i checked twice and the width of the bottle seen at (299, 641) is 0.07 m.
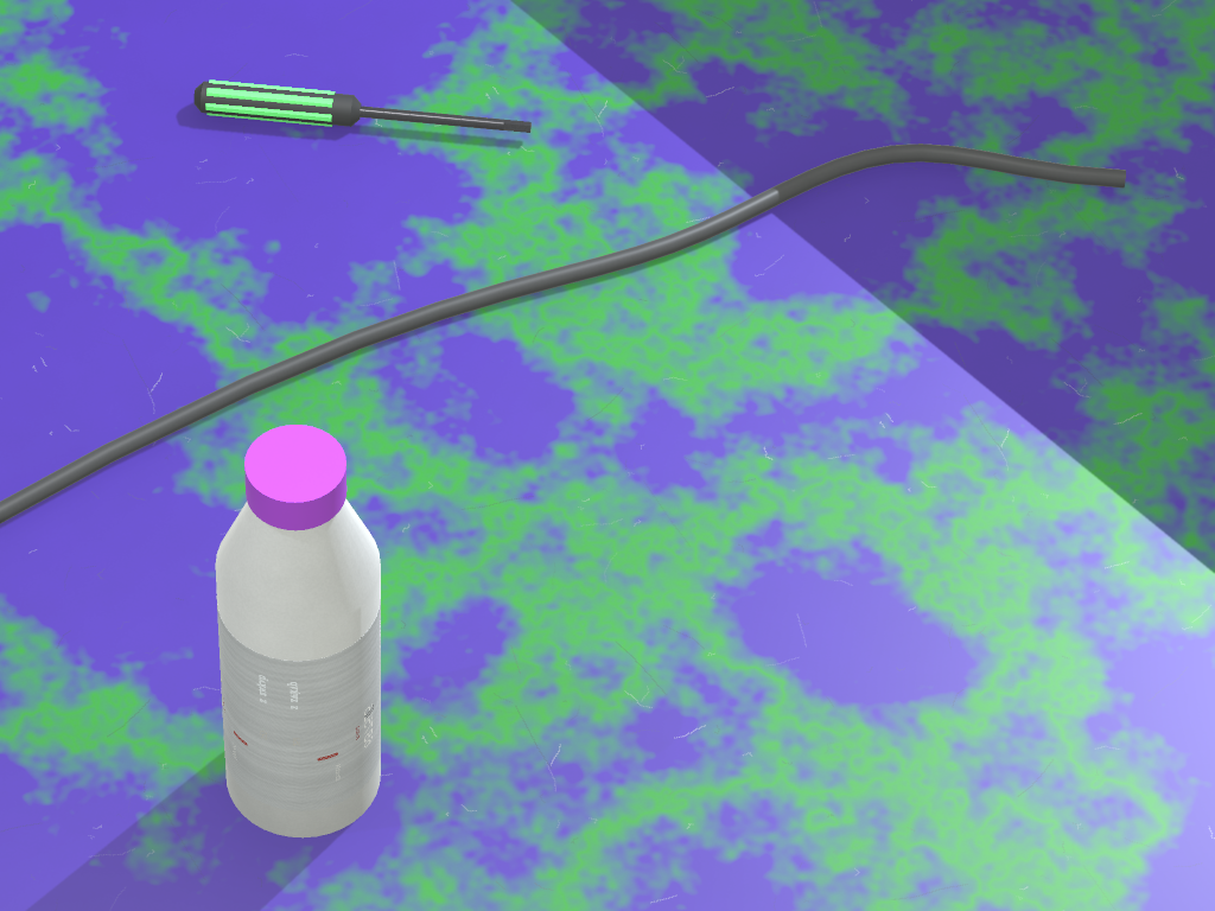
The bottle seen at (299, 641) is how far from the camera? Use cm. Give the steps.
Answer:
Actual span = 7.0 cm (your figure)
Edge pixels: (218, 631), (380, 631)
Span in pixels = 380 - 218 = 162 px
Focal length: about 4130 px
Depth = focal length * actual span / span in pixels = 4130 * 7.0 / 162 = 178.5 cm
